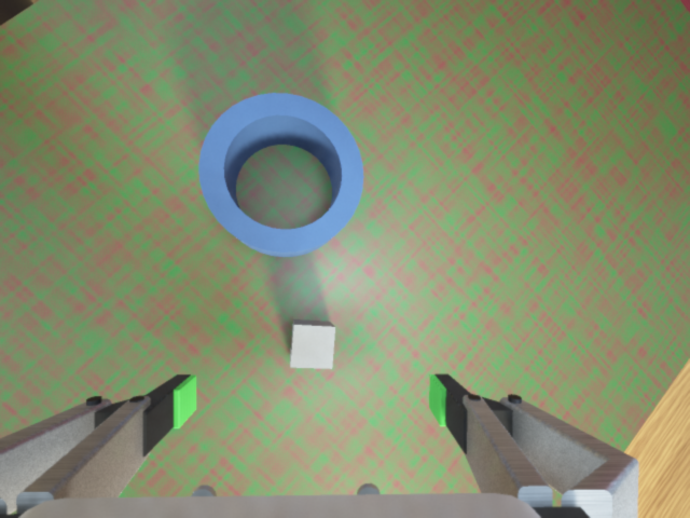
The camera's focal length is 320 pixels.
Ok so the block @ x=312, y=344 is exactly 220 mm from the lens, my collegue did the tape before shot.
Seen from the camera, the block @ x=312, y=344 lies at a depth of 220 mm.
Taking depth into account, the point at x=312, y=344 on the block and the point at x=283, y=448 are 89 mm apart.
